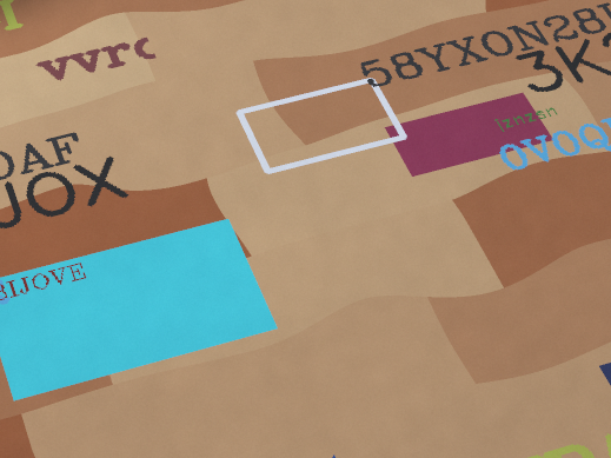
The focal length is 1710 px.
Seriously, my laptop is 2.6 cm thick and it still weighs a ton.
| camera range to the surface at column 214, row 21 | 60 cm |
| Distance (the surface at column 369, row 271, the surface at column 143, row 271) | 7 cm |
